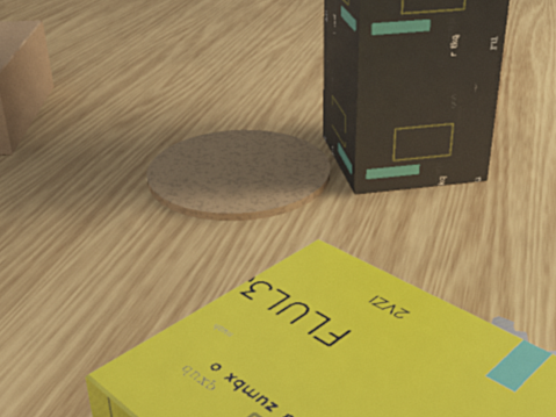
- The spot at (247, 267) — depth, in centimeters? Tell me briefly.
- Maybe 31.1 centimetres.
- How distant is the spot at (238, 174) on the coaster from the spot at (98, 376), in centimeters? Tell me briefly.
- 18.6 centimetres
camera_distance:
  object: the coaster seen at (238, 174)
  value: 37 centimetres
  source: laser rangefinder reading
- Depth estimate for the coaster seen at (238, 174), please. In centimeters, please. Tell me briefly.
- That's 37 centimetres.
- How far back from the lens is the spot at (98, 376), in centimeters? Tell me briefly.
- That's 19.8 centimetres.
